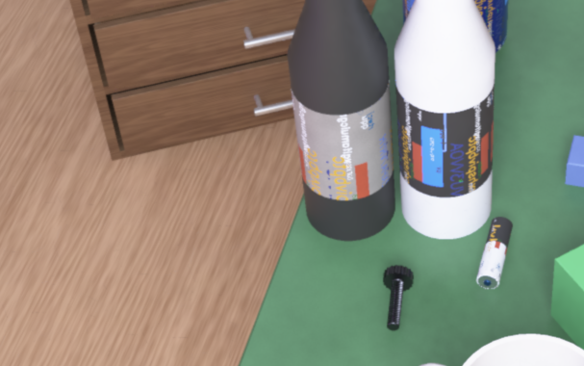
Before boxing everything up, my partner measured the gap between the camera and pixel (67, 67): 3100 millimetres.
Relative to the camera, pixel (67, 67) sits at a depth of 3100 millimetres.
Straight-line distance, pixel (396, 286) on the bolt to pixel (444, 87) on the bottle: 187 millimetres.
